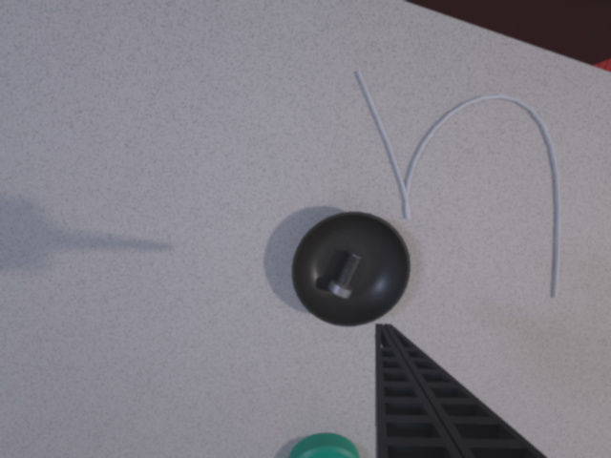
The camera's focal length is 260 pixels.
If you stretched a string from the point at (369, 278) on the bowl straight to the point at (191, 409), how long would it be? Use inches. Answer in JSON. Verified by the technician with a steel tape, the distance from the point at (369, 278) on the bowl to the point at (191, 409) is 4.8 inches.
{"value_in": 4.8}
